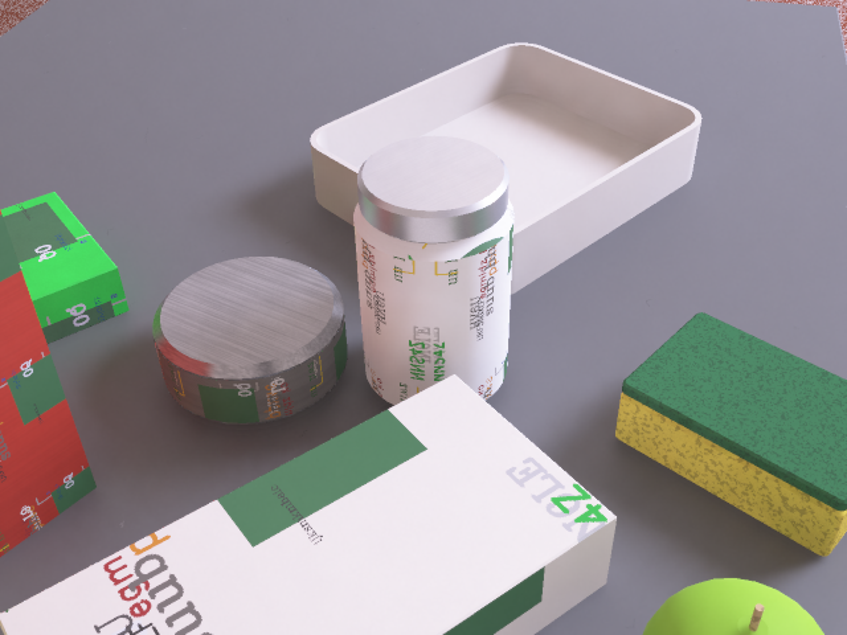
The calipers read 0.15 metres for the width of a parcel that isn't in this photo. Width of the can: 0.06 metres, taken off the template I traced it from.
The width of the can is 0.06 metres.
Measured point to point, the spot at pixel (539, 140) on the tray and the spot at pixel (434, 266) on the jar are 0.194 metres apart.
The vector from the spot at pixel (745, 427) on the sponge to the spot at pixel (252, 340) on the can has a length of 0.152 metres.
